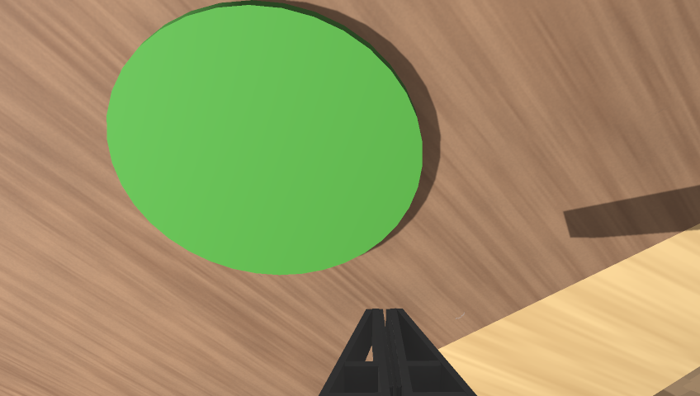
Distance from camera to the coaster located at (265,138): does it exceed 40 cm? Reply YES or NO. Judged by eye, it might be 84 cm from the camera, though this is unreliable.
NO
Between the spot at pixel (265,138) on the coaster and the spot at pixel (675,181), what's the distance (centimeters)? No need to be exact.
My estimate is 12 cm.
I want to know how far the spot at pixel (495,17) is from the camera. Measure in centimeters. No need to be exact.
Roughly 13 cm from the viewpoint.
